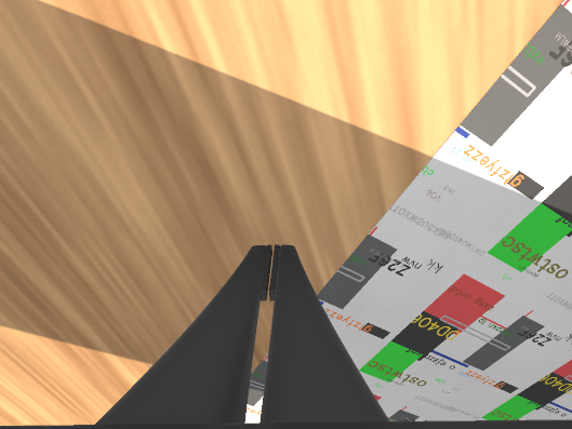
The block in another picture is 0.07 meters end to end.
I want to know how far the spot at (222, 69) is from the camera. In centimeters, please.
8.8 cm
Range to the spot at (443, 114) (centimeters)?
9.1 cm
